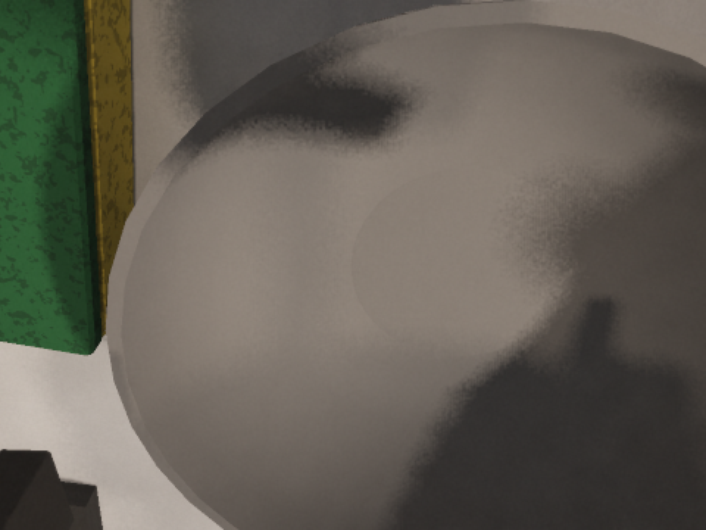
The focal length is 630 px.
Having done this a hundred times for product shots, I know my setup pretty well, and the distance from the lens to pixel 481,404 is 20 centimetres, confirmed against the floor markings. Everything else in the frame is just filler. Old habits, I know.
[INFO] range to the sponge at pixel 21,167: 14.2 centimetres
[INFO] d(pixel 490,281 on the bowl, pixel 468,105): 5.5 centimetres
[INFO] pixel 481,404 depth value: 20 centimetres
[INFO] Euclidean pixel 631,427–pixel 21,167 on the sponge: 17.4 centimetres
